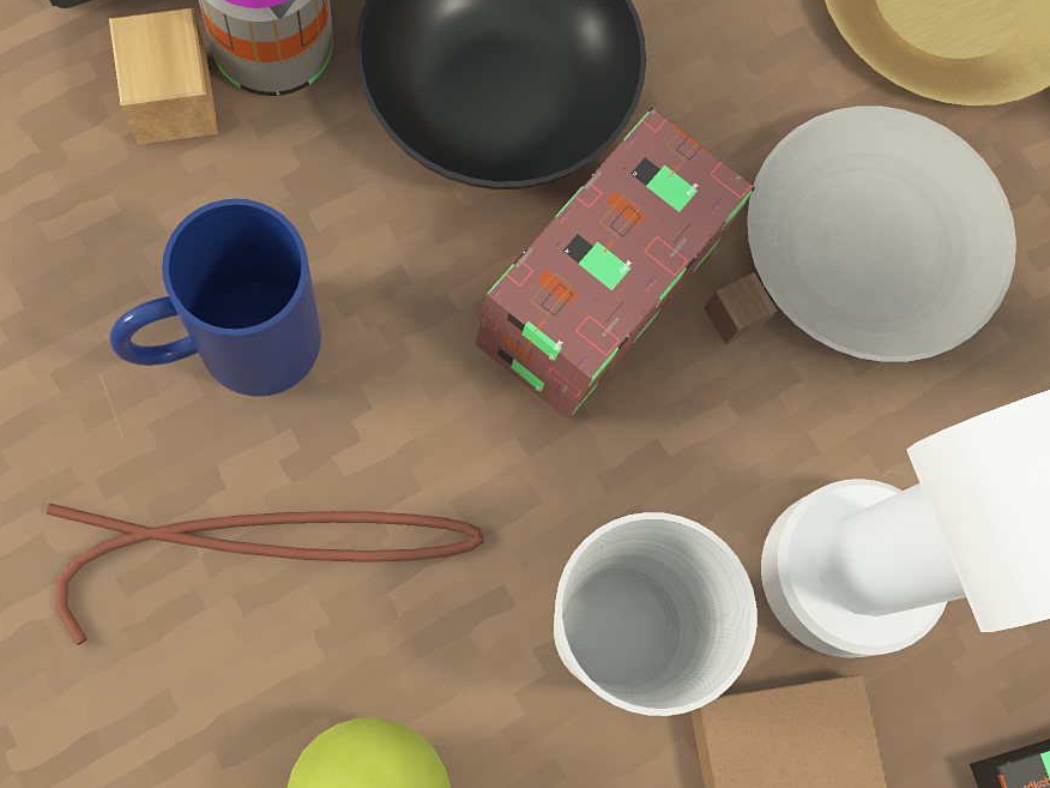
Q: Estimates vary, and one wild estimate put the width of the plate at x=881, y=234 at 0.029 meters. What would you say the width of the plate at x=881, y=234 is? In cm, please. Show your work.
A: Depth ≈ 63.0 cm
Edges: (785, 137), (978, 330)
Size in the image = √((978 − 785)² + (330 − 137)²) = 273 px
Focal length ≈ 1150 px
Physical size = depth × size in the image ÷ focal length = 63.0 × 273 ÷ 1150 = 15.0 cm
